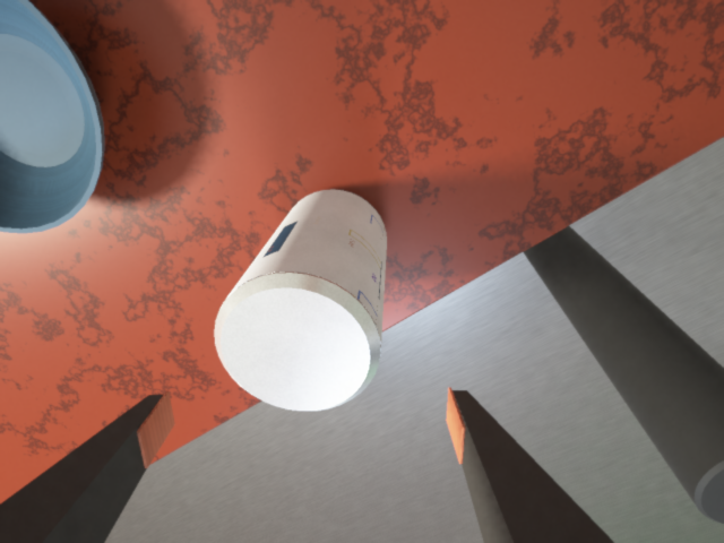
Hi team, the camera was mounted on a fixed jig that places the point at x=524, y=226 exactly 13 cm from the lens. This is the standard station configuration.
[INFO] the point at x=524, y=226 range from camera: 13 cm.
